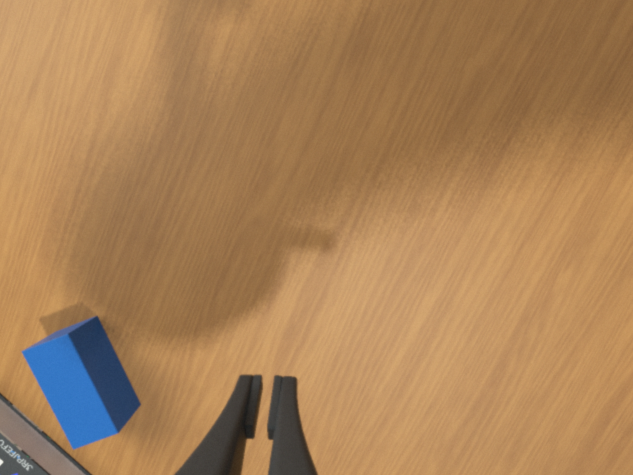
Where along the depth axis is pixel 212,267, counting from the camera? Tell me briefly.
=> 20.9 centimetres from the camera.
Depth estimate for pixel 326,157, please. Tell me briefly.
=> Pixel 326,157 sits about 20 centimetres away.
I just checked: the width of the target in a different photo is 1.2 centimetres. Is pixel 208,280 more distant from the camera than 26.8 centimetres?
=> No
